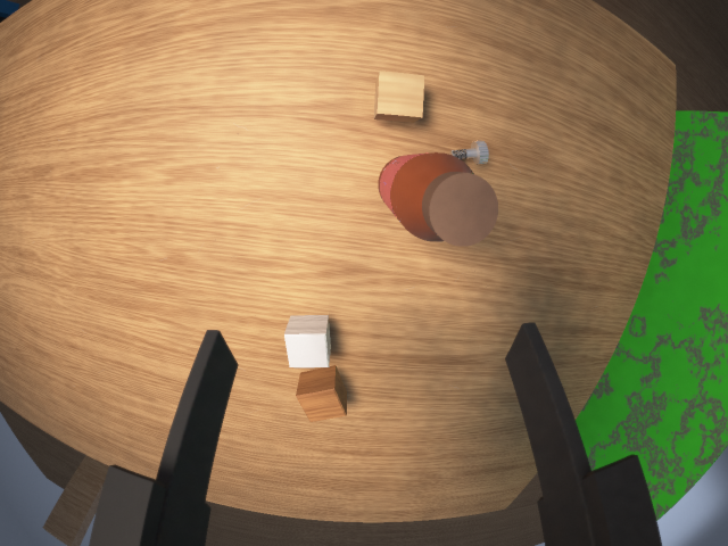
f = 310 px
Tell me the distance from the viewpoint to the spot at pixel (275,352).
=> Approximately 289 mm.
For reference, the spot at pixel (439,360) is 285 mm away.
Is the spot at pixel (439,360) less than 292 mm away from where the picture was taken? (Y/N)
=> Y.
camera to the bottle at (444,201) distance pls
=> Approximately 110 mm.
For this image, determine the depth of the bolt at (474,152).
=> Approximately 207 mm.
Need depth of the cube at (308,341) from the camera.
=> Approximately 233 mm.
